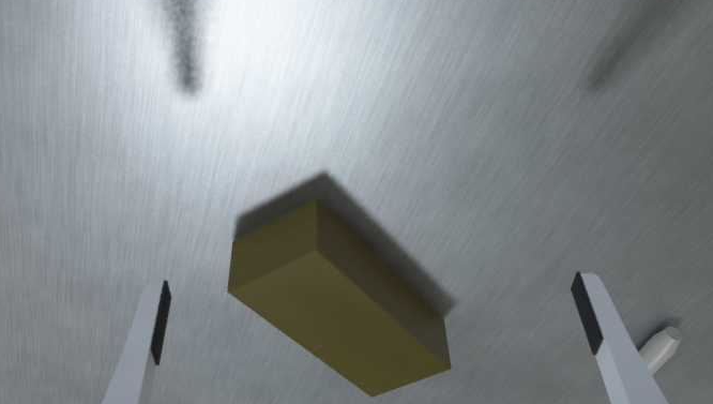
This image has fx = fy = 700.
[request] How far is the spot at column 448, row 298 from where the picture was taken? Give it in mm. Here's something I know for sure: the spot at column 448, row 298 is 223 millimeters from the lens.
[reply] 223 millimeters
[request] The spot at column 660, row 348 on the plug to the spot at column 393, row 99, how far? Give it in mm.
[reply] Around 137 millimeters
